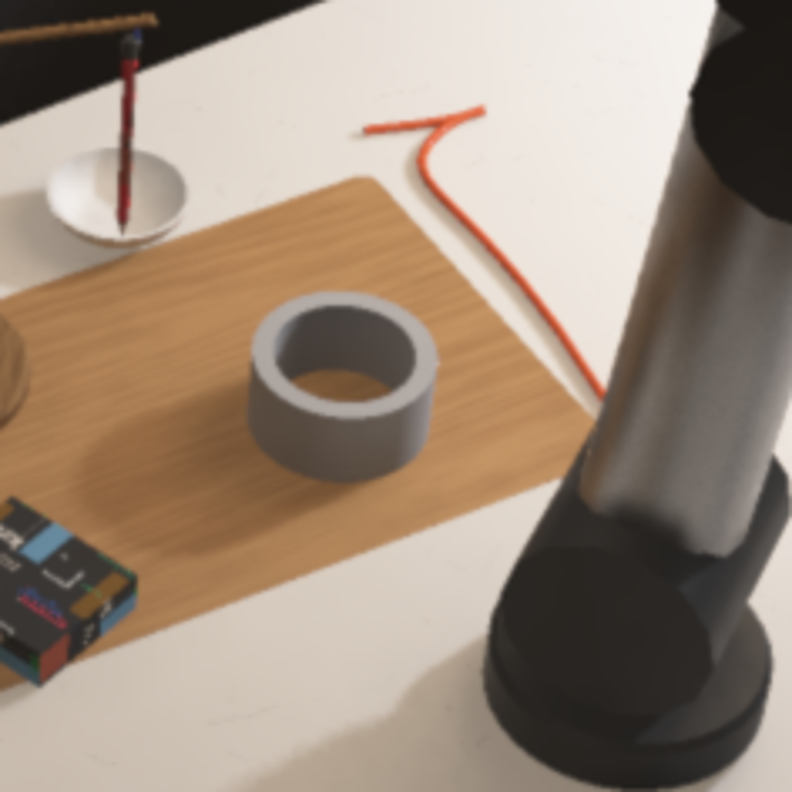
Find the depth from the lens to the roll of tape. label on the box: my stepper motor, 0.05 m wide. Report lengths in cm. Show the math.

Physical size ≈ 9.5 cm
Edge pixels: (250, 387), (431, 387)
Size in pixels = 431 - 250 = 181 px
Focal length ≈ 3920 px
Distance from the camera = focal length * physical size / size in pixels = 3920 * 9.5 / 181 = 205.7 cm
